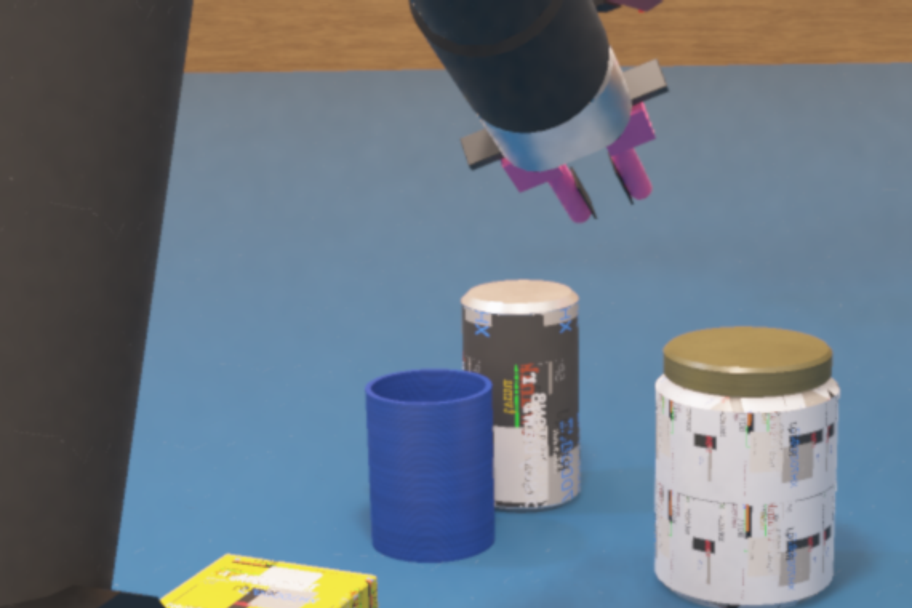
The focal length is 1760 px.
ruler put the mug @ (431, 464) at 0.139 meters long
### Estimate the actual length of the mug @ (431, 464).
0.139 meters

